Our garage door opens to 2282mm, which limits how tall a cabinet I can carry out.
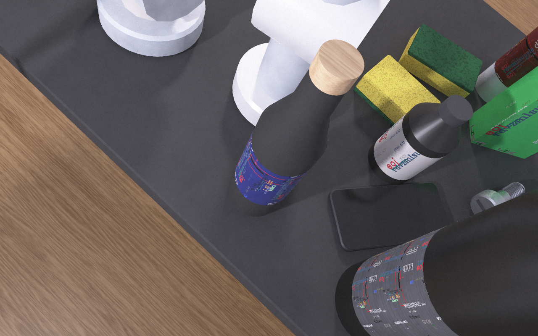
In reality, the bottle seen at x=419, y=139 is 61mm wide.
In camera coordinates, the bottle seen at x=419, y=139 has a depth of 418mm.
